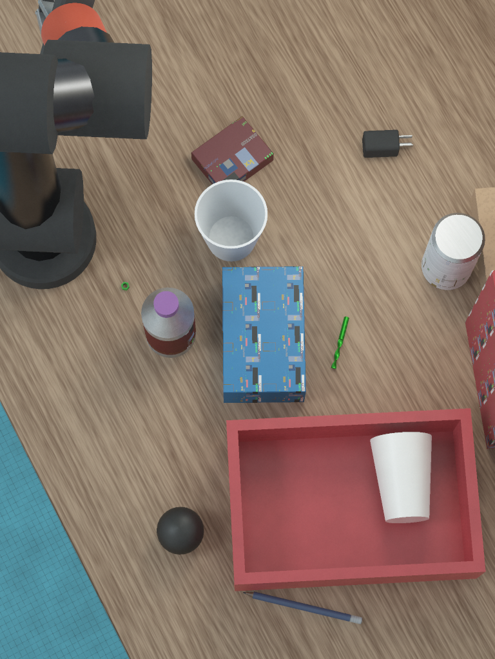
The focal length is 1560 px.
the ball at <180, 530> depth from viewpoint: 1.89 m
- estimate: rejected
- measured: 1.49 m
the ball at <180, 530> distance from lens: 1.49 m
